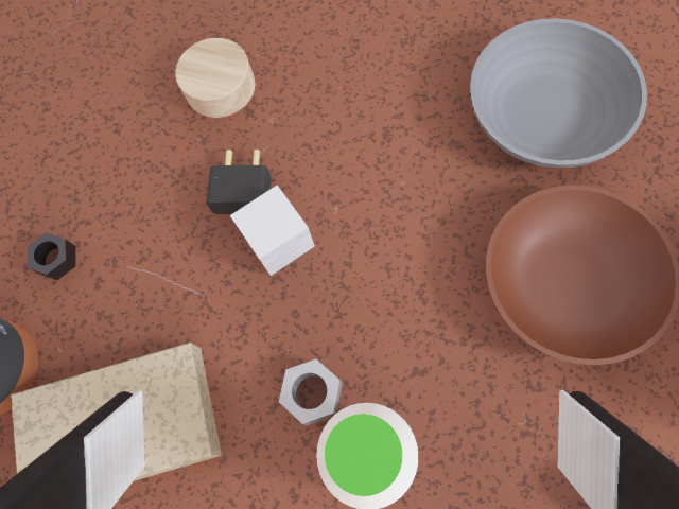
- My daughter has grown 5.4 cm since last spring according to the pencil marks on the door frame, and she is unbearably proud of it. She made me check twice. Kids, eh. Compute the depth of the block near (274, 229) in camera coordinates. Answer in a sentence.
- The depth is 35 cm.
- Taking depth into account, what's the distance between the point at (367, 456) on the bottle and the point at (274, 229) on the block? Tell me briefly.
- approx 17 cm
